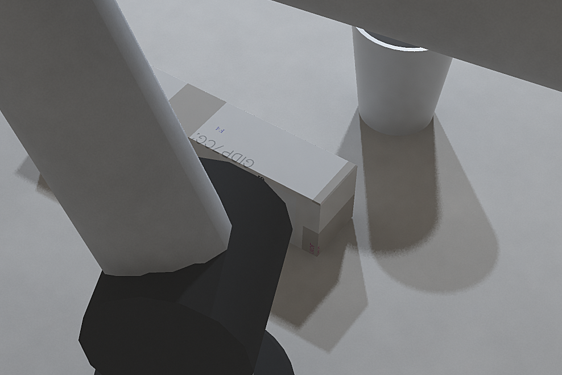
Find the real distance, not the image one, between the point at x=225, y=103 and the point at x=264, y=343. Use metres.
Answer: Roughly 0.172 m.
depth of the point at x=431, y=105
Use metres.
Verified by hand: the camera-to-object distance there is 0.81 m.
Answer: 0.81 m.
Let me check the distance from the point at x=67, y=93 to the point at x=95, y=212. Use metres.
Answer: Roughly 0.061 m.
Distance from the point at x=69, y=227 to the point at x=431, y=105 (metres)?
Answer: Roughly 0.237 m.
